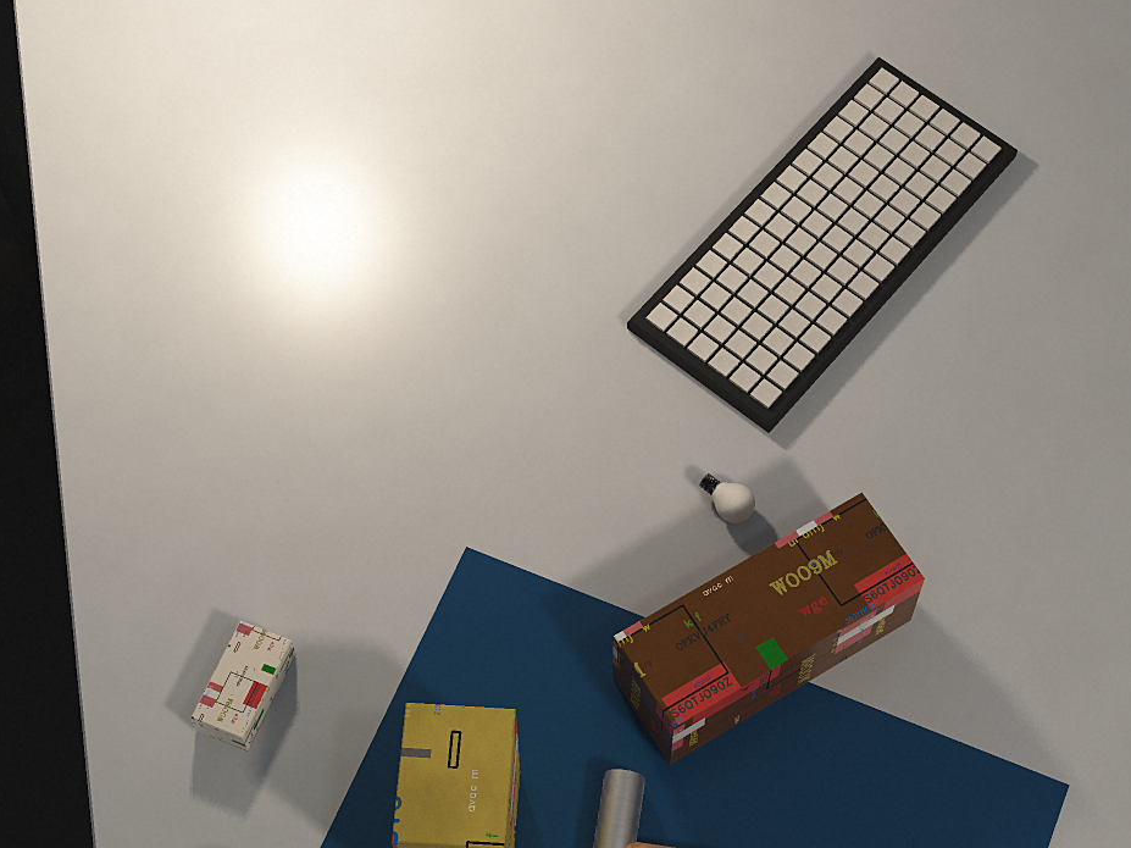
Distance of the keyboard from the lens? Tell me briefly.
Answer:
Close to 176 cm.
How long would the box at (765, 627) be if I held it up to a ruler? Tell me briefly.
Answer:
I make the box at (765, 627) about 20 cm.
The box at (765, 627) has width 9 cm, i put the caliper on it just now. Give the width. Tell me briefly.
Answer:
Based on your figure, 9 cm.
